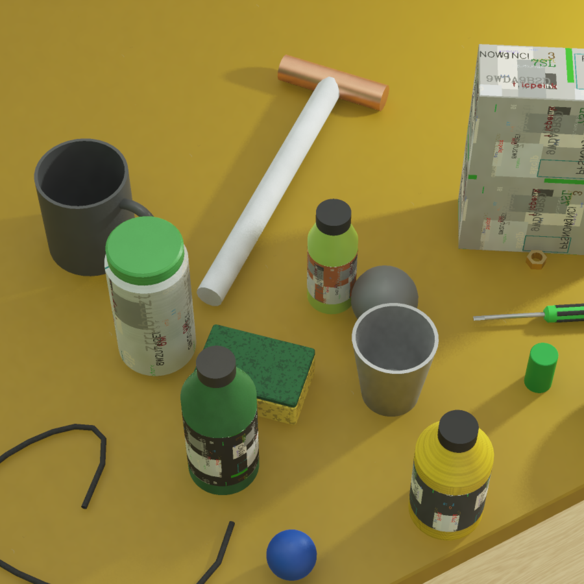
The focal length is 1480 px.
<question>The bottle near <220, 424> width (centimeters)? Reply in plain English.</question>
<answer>roughly 5.7 cm</answer>
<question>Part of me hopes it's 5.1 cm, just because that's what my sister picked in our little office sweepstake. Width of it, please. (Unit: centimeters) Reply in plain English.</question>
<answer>It measures about 5.7 cm.</answer>
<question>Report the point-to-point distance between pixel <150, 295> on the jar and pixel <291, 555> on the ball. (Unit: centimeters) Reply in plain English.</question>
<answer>Looks like 23.4 cm.</answer>
